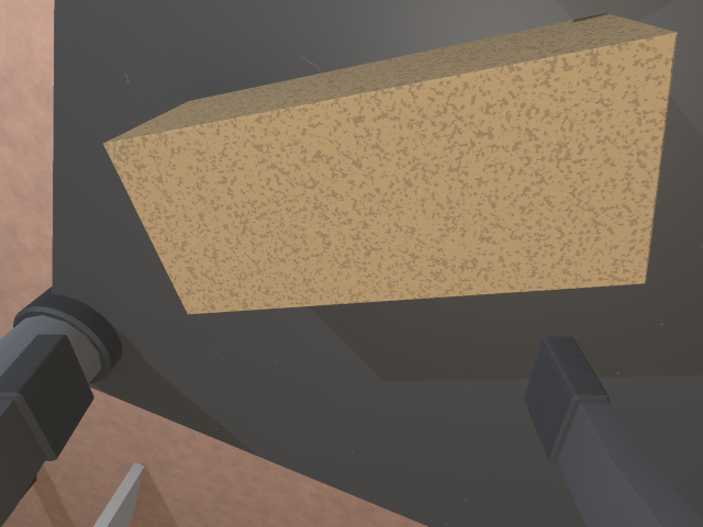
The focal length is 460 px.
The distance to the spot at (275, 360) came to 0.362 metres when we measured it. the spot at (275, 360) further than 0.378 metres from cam no
